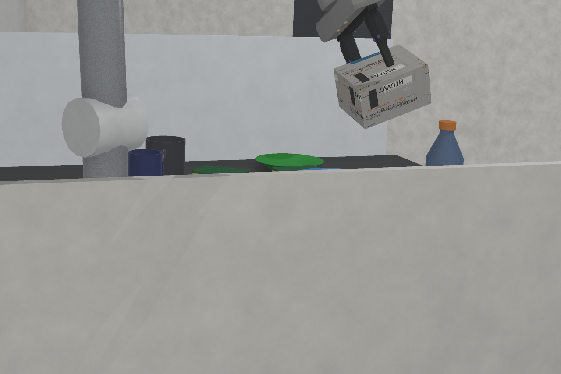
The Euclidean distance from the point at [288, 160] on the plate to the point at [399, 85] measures 113.5 cm.
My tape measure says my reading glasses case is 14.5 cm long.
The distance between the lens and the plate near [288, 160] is 228.3 cm.
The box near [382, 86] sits 114.8 cm from the camera.
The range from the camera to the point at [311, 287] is 136.3 cm.
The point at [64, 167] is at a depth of 212.4 cm.
